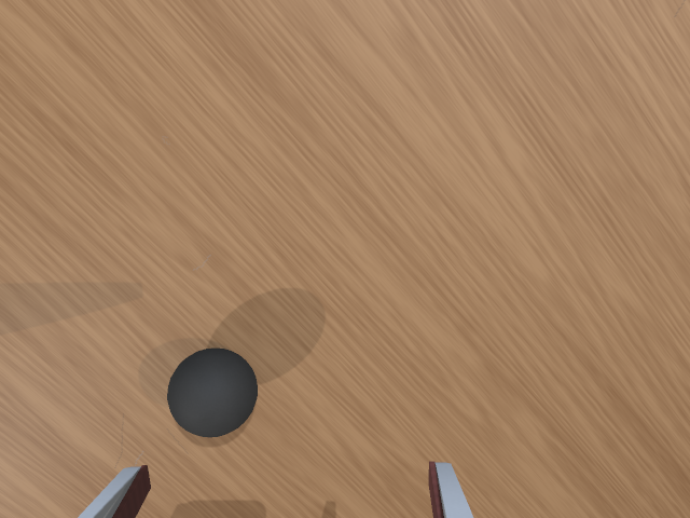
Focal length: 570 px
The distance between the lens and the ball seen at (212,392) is 0.27 m.
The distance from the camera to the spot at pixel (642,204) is 0.27 m.
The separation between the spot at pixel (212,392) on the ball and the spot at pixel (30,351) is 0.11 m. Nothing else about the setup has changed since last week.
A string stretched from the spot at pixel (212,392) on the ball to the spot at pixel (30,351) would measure 0.11 m.
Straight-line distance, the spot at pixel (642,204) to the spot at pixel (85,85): 0.26 m.
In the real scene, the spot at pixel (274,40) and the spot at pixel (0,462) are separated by 0.27 m, point to point.
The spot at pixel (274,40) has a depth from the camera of 0.25 m.
